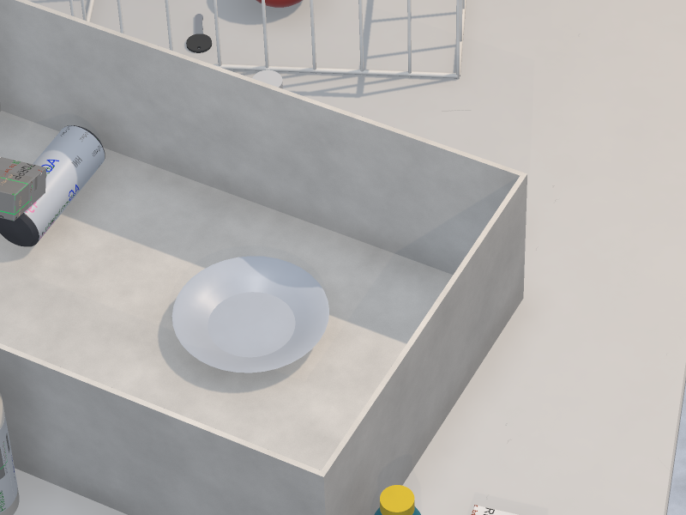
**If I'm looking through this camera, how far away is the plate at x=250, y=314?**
8.8 feet

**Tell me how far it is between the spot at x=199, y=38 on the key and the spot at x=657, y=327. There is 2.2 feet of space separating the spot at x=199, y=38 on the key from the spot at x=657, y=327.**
2.2 feet

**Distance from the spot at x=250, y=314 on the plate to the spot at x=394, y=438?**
1 foot

